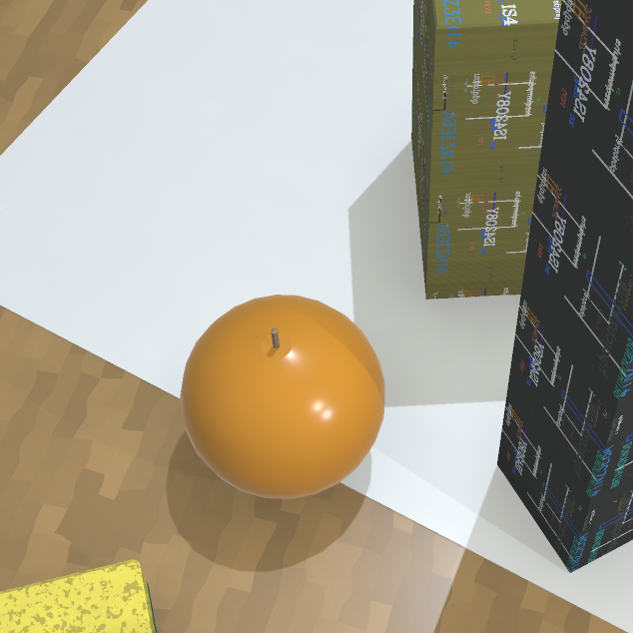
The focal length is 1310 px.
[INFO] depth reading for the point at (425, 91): 20.3 inches
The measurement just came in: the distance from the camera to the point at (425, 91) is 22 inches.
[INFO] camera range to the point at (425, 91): 22 inches
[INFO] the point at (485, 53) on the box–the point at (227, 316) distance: 6 inches
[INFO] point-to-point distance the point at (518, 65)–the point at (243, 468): 7.6 inches
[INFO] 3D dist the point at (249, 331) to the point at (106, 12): 11.8 inches
